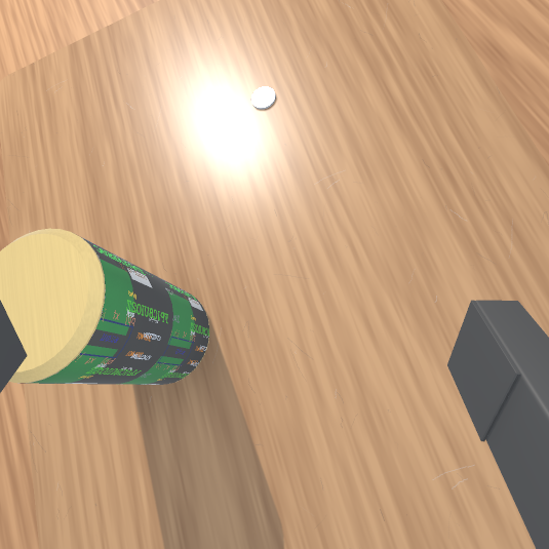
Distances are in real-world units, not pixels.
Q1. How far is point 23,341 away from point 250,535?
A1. roughly 169 mm

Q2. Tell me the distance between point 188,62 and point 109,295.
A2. roughly 260 mm

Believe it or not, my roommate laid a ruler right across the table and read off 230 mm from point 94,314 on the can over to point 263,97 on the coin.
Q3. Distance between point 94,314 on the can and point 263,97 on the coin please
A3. 230 mm

